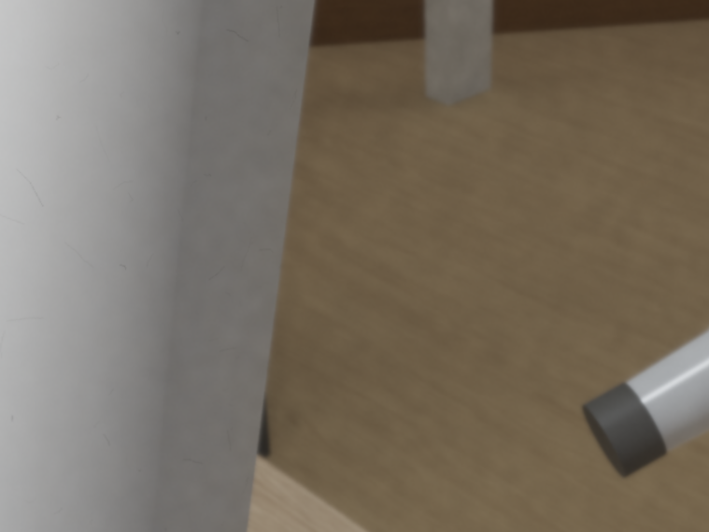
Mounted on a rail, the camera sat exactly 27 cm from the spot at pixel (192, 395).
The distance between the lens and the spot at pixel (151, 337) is 25.9 cm.
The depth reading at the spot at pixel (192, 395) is 27 cm.
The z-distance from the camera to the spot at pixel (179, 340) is 26.2 cm.
